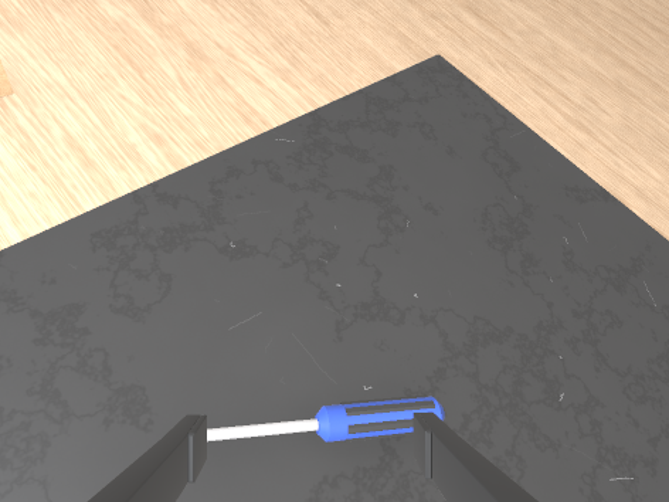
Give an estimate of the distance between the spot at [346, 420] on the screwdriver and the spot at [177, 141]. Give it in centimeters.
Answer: approx. 103.4 cm
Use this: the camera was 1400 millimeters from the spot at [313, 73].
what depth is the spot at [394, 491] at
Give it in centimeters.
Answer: approx. 18.1 cm
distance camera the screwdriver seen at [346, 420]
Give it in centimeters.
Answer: approx. 17.7 cm
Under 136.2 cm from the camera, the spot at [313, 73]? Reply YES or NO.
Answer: NO
